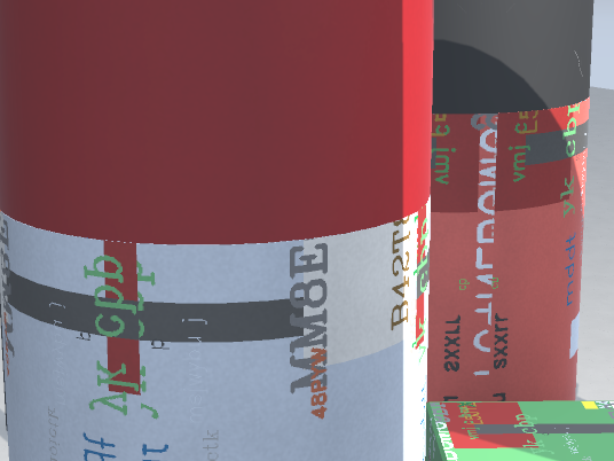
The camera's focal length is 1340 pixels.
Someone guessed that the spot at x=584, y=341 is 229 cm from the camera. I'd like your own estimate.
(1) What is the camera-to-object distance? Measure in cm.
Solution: Close to 285 cm.
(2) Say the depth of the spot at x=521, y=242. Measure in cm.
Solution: The spot at x=521, y=242 sits about 33 cm away.
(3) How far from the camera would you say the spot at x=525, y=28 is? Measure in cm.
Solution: Around 32 cm.
